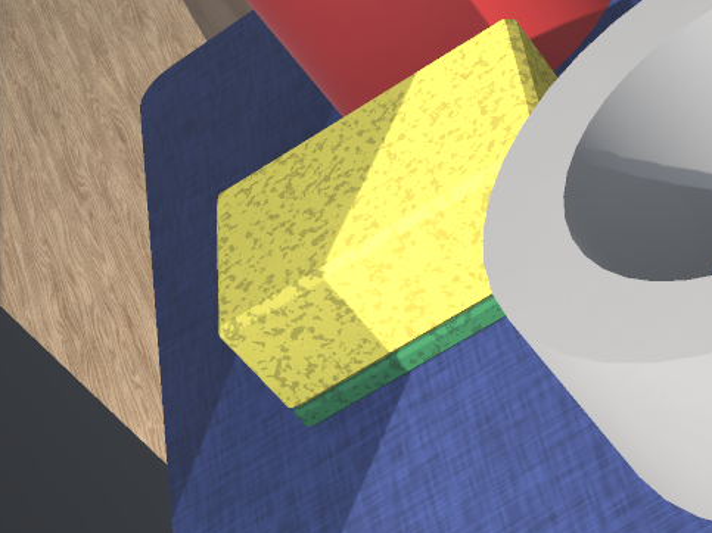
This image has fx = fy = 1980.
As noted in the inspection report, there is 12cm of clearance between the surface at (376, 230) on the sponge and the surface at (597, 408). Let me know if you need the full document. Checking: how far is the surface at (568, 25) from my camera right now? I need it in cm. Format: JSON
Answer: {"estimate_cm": 66.2}
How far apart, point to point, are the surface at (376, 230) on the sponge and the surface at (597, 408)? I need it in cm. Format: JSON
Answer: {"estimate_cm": 12}
